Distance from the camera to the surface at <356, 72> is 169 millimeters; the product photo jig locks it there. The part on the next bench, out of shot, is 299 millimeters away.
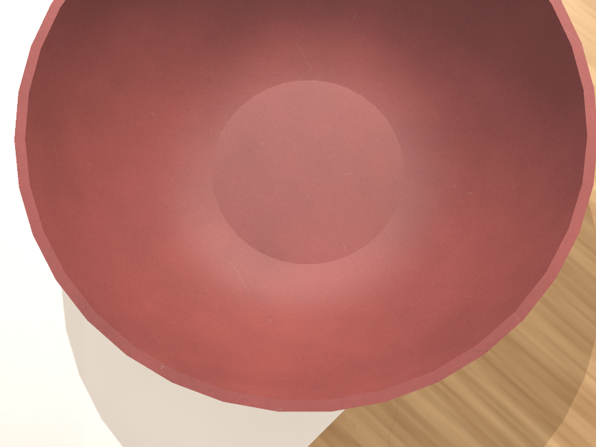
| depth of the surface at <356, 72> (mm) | 169 |
